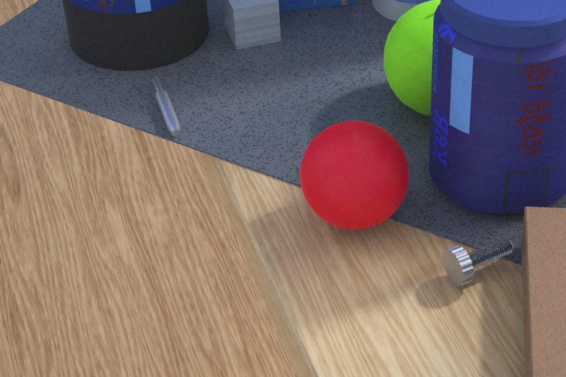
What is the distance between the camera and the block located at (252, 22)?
0.797 m.
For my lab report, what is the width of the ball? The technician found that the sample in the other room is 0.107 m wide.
0.054 m.
